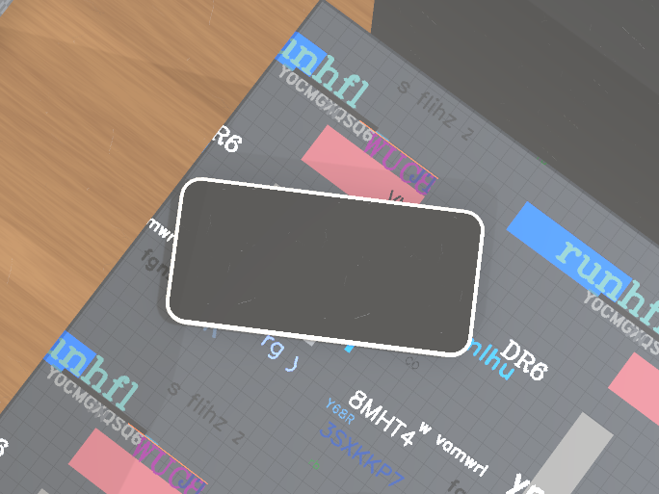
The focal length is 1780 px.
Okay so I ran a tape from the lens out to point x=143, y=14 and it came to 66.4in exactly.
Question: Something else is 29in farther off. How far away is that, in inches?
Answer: 95.4

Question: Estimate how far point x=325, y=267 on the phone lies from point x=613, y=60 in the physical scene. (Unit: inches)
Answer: 7.8

